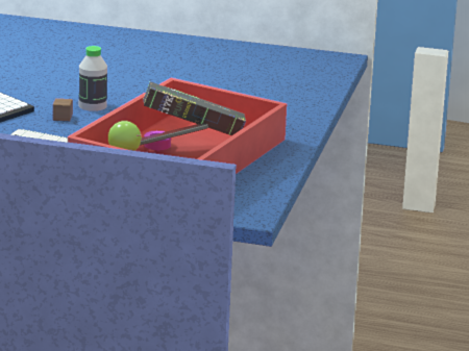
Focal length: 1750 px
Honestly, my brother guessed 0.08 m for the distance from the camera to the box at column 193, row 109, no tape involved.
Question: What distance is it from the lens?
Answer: about 3.32 m

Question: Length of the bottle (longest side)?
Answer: about 0.13 m

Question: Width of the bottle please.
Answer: about 0.05 m

